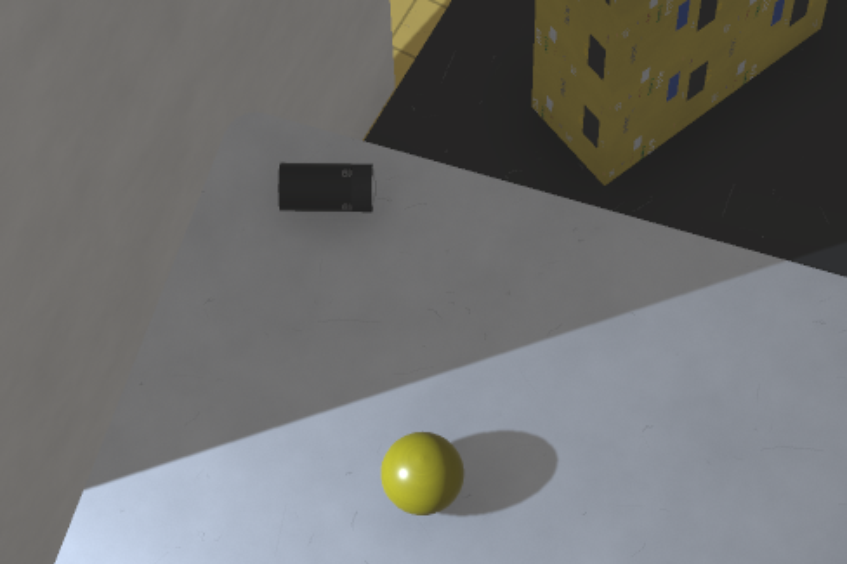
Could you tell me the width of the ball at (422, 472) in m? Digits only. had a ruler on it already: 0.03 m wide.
0.03

